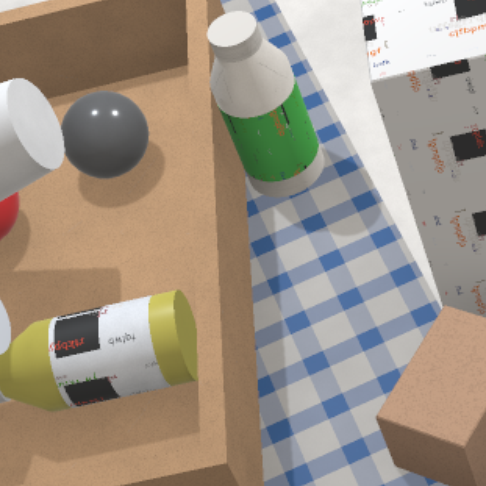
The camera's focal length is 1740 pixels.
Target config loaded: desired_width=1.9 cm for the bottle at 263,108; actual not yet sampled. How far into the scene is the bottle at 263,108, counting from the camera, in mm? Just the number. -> 1035
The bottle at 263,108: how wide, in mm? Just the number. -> 49
